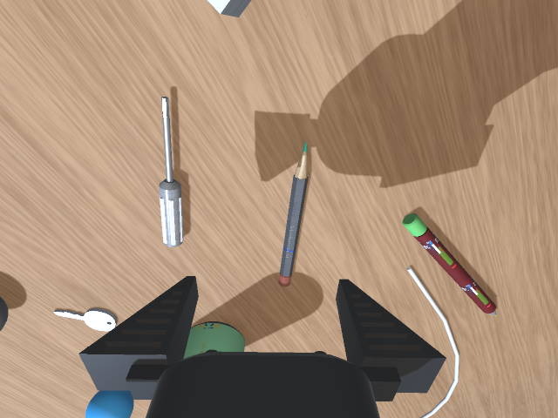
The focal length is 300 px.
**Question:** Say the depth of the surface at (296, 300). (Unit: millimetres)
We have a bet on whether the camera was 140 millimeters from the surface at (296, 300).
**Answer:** 243 millimeters

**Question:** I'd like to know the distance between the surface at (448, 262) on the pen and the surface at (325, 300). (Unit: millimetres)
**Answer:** 96 millimeters

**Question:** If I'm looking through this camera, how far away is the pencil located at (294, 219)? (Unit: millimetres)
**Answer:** 192 millimeters

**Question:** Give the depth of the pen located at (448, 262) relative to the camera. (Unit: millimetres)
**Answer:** 206 millimeters

